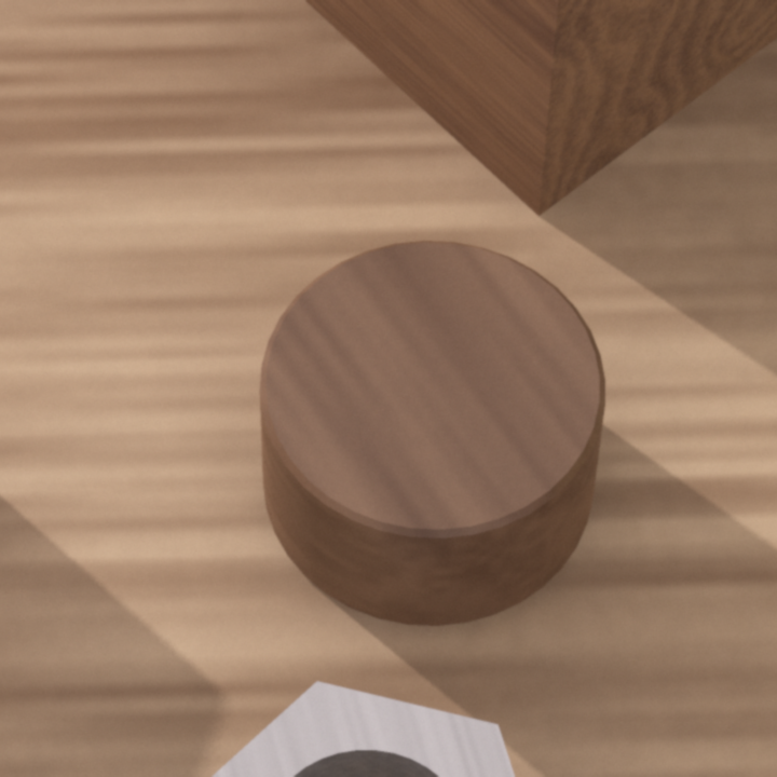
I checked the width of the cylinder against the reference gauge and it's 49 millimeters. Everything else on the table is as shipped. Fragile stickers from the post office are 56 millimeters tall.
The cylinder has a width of 49 millimeters.
